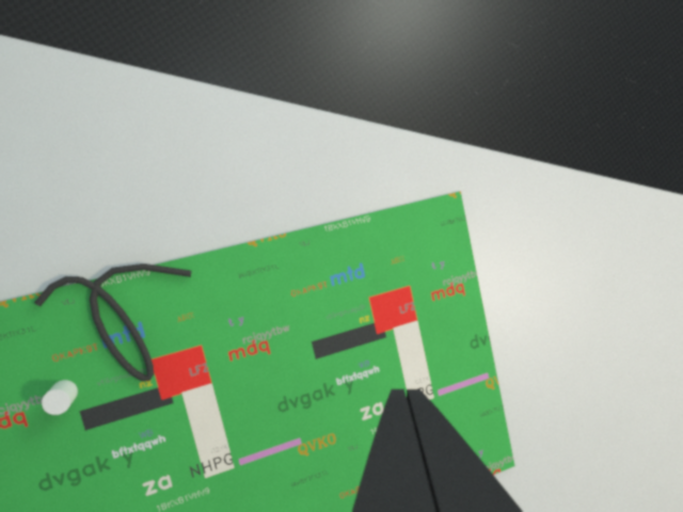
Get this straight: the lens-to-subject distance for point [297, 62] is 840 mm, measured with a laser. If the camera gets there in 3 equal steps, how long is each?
280 mm
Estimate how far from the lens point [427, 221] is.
384 mm
